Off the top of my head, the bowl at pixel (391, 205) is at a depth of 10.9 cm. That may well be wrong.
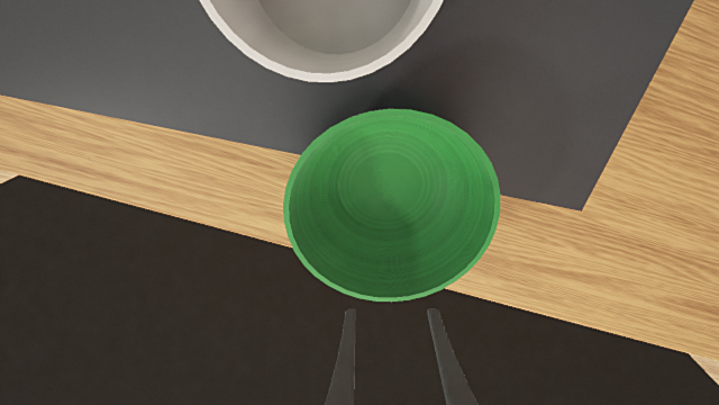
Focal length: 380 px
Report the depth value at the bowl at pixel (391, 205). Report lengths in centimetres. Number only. 24
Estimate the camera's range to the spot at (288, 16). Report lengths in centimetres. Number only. 19.3
